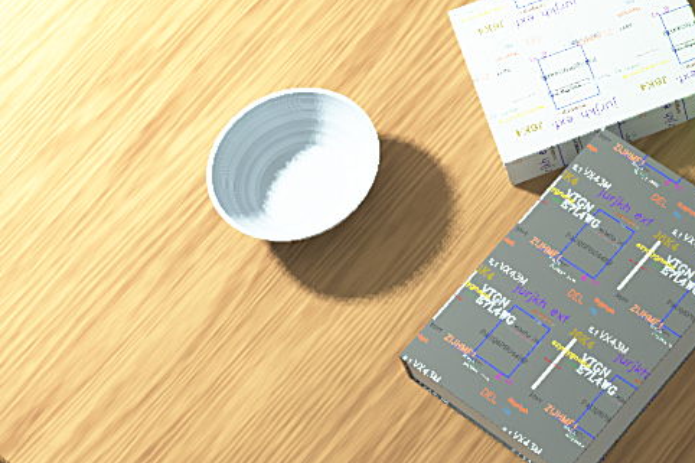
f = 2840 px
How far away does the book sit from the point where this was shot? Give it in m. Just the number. 1.74
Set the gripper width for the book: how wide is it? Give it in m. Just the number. 0.14
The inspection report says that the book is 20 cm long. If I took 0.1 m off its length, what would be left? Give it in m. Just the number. 0.1
